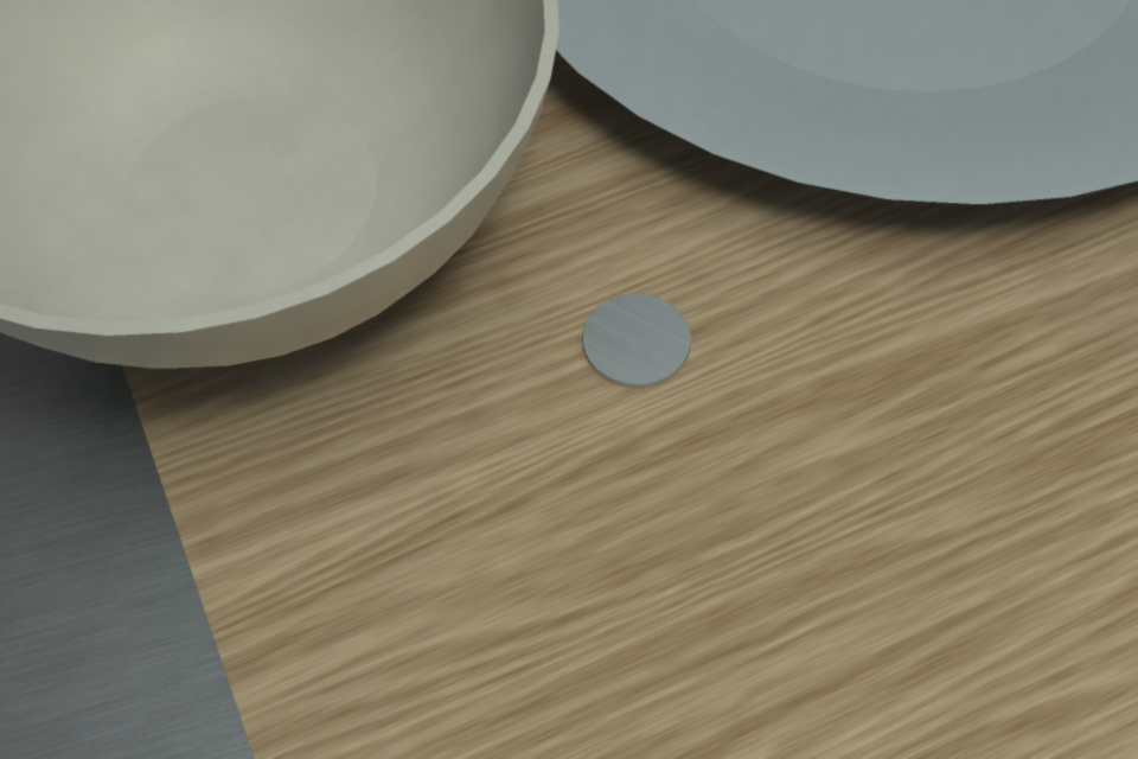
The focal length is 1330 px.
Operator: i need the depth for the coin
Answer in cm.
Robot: 30.6cm
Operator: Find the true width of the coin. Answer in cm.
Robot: 2.5cm
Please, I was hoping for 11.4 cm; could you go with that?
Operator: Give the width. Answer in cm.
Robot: 2.5cm
